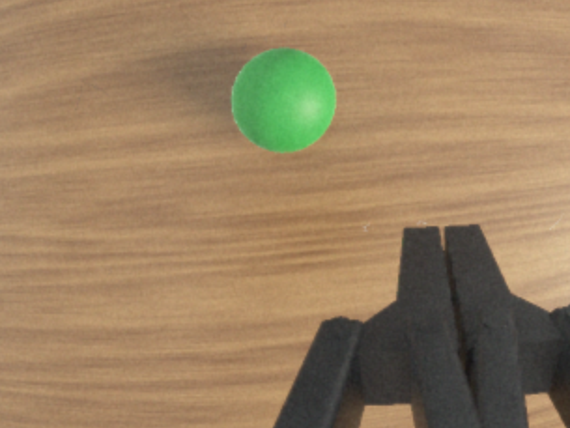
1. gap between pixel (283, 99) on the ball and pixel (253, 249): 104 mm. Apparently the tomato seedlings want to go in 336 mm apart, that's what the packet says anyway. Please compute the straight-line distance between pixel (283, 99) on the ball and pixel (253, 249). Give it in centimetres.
10.4 cm
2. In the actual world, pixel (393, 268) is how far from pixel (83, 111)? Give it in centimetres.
about 22.6 cm
